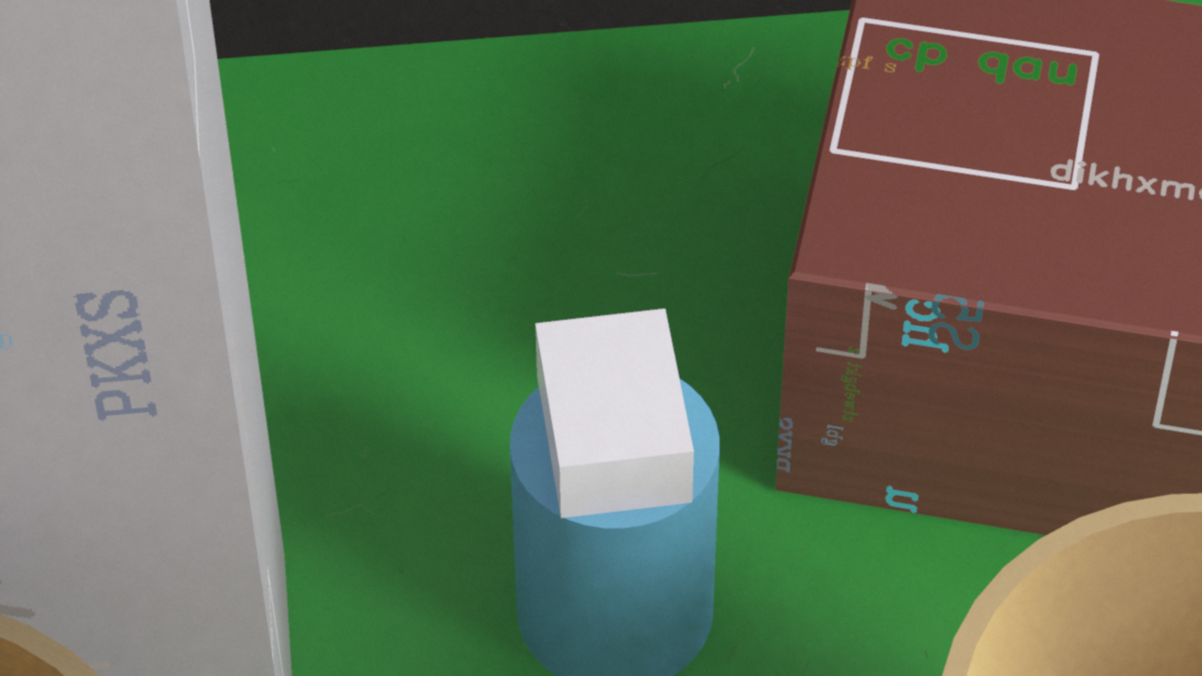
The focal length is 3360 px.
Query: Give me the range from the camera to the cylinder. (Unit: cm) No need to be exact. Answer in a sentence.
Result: Its depth is about 50 cm.
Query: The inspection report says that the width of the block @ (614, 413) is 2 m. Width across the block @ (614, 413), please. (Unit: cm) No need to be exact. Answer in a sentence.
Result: 2 m can't be right. It looks like about 2 cm.
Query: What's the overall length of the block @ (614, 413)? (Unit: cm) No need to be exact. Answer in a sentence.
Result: It's 3 cm long.
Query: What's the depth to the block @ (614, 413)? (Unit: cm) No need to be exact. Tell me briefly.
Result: Around 49 cm.
